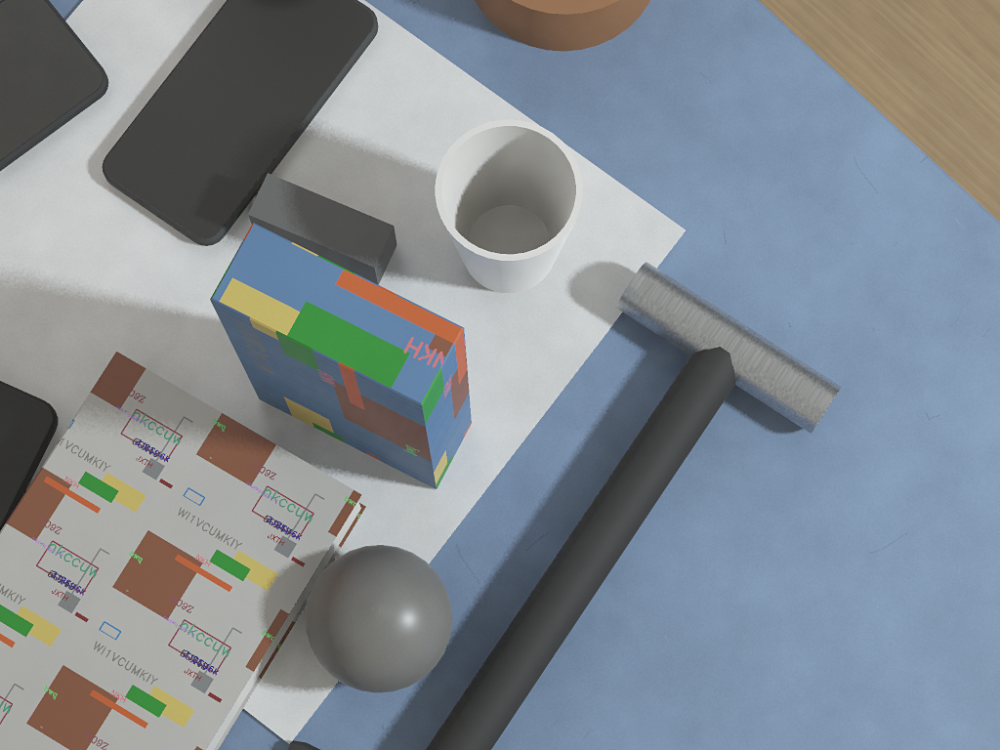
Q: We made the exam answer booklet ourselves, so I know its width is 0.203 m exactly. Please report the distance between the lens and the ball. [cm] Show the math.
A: Actual span ≈ 6.6 cm
Endpoints: (327, 670), (431, 566)
Apparent span = √((431 - 327)² + (670 - 566)²) = 147 px
Focal length ≈ 2270 px
Depth = focal length · actual span / apparent span = 2270 · 6.6 / 147 = 101.9 cm
